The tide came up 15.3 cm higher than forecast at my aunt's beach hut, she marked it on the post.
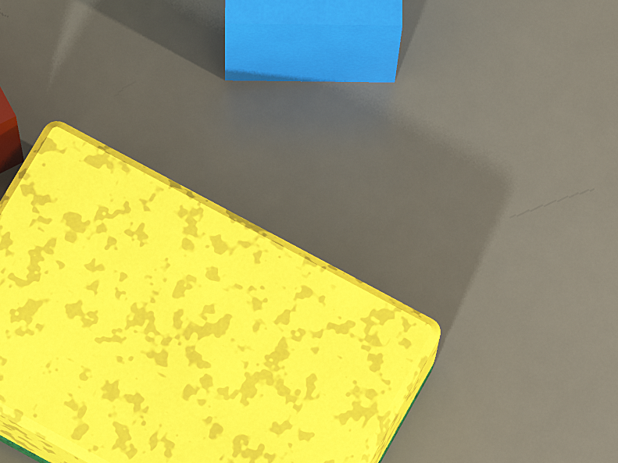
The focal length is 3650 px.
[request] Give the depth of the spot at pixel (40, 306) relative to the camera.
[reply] 79.7 cm.
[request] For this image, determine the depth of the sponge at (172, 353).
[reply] 79.5 cm.
